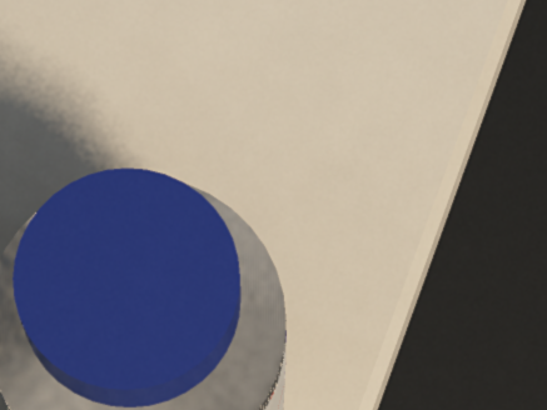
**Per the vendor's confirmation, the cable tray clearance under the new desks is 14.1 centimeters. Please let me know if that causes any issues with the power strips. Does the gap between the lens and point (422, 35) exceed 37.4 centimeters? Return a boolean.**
true

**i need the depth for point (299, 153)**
51.2 centimeters

